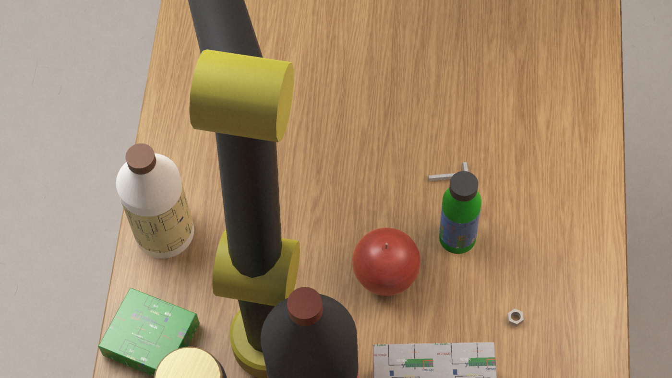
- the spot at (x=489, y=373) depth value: 1327 millimeters.
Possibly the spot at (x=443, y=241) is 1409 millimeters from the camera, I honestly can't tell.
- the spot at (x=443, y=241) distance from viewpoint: 1466 millimeters.
